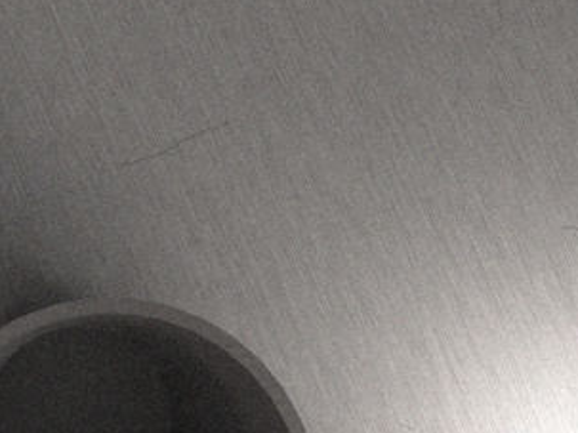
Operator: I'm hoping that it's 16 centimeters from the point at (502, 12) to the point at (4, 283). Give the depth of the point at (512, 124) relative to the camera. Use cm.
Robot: roughly 29.7 centimeters
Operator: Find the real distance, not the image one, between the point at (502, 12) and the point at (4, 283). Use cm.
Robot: roughly 16.3 centimeters
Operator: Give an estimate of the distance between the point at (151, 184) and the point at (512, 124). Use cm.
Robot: roughly 10.7 centimeters
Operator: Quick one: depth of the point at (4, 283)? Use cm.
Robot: roughly 25.6 centimeters
